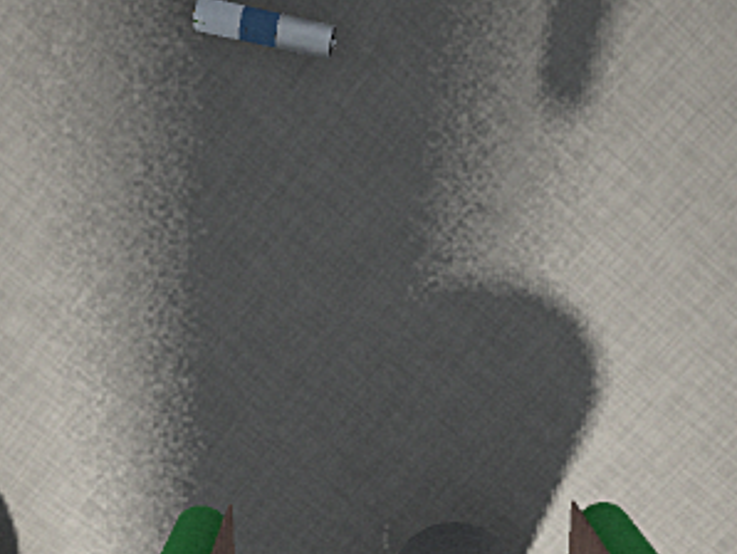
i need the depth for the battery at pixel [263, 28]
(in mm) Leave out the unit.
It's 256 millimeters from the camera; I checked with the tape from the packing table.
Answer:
256
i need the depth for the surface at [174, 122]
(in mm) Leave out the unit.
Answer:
270
